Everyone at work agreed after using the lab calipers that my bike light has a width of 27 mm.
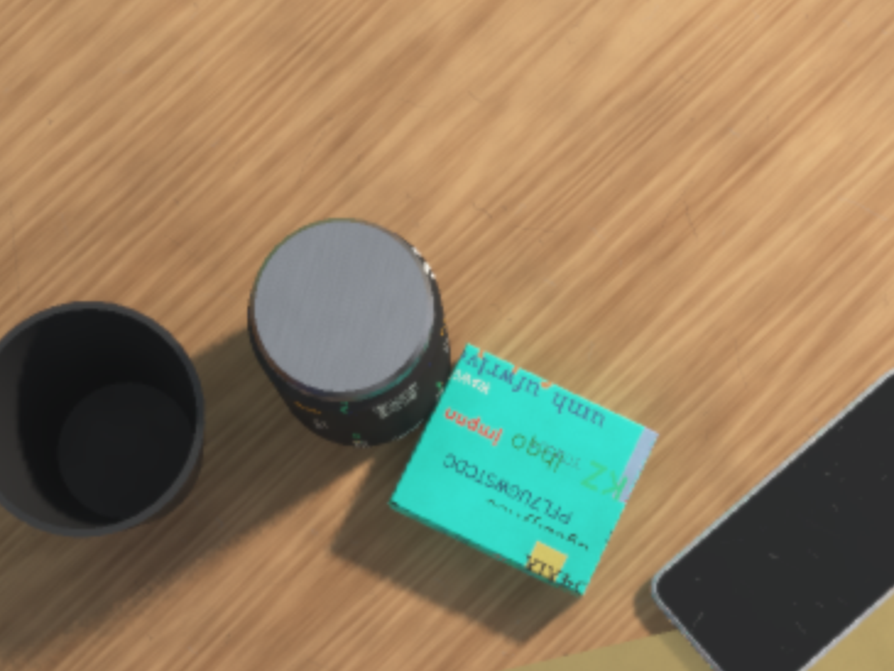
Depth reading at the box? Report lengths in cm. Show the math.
True size: about 8.4 cm
Opposite edges: (428, 425), (618, 516)
Size in pixels = sqrt((618 - 428)^2 + (516 - 425)^2) = 211 px
Focal length: about 2580 px
Distance from the camera = focal length * true size / size in pixels = 2580 * 8.4 / 211 = 102.7 cm
